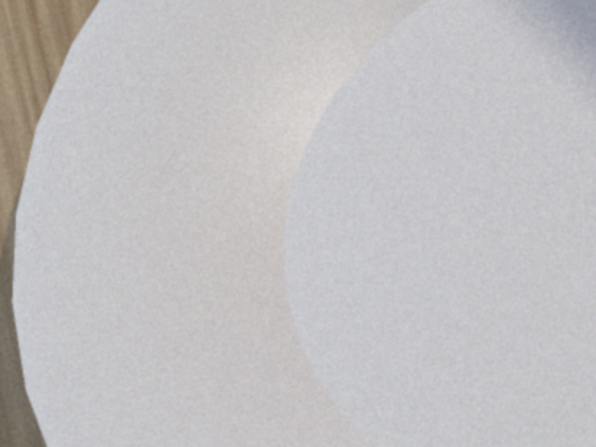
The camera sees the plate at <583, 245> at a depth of 388 mm.
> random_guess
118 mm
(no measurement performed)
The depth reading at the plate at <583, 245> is 388 mm.
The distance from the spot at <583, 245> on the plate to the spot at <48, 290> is 79 mm.
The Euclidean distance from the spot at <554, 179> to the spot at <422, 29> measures 37 mm.
